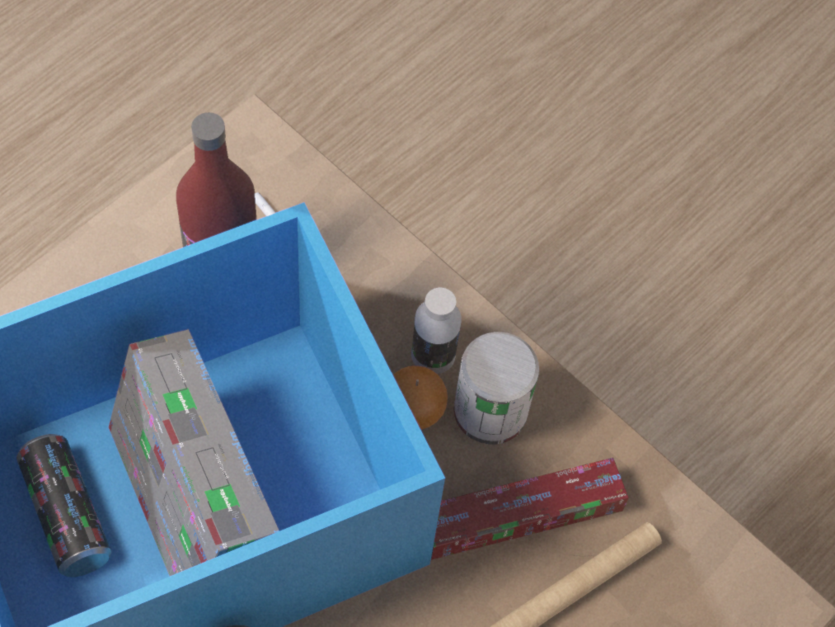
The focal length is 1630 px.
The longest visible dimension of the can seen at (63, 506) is 0.14 m.
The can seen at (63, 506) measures 0.05 m across.
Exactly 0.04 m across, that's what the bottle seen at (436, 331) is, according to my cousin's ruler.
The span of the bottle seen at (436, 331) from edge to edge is 0.04 m.
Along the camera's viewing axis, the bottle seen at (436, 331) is 1.47 m out.
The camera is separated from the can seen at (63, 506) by 1.43 m.
